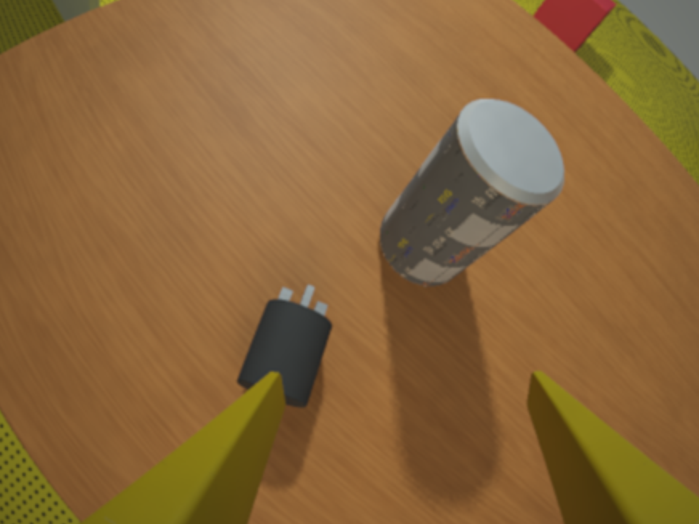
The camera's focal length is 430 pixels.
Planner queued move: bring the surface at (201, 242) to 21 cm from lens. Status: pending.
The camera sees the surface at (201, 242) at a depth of 25.9 cm.
